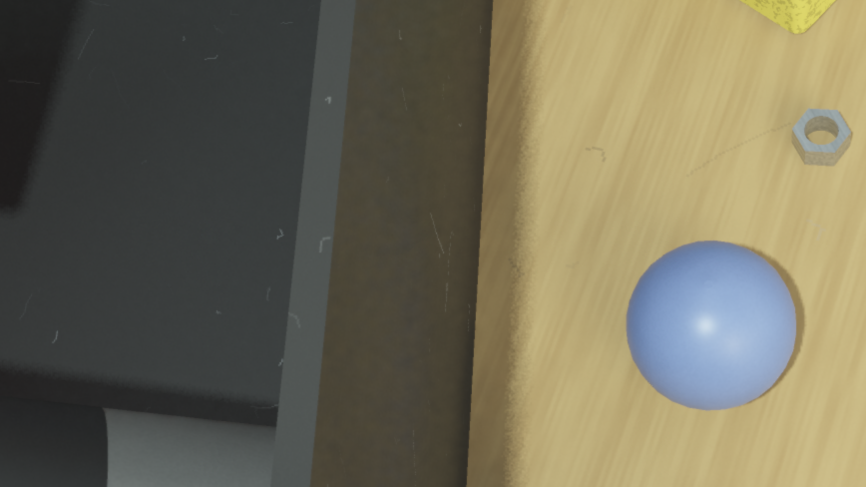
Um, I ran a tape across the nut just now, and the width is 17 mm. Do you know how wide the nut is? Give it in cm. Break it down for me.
True size ~ 1.7 cm (your figure)
Answer: 1.7 cm
